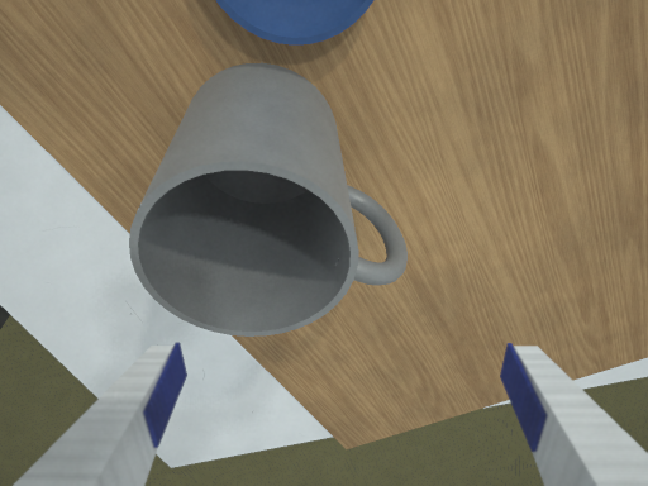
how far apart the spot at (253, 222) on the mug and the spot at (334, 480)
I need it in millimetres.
1891mm

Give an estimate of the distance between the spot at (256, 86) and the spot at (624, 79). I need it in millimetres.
189mm

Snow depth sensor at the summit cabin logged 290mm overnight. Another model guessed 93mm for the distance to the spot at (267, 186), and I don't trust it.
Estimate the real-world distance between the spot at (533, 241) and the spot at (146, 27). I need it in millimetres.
256mm

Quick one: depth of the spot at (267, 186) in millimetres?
254mm

